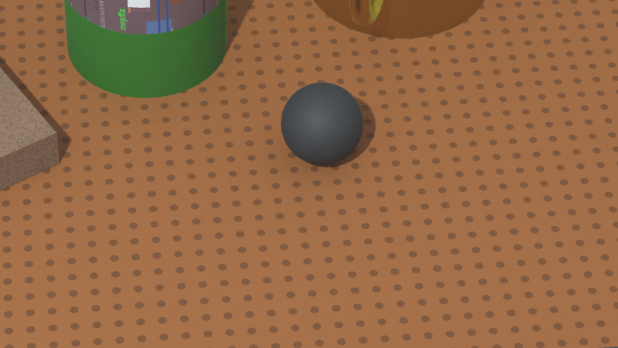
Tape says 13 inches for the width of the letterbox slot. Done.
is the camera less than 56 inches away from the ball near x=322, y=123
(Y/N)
Y
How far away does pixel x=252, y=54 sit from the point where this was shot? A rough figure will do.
42 inches
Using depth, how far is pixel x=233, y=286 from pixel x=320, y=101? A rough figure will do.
4 inches
